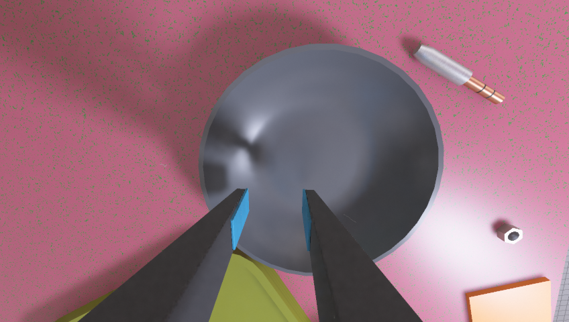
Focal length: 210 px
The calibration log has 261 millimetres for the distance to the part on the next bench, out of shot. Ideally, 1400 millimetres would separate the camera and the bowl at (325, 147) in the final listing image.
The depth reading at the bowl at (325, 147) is 152 millimetres.
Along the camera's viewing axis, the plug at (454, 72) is 130 millimetres out.
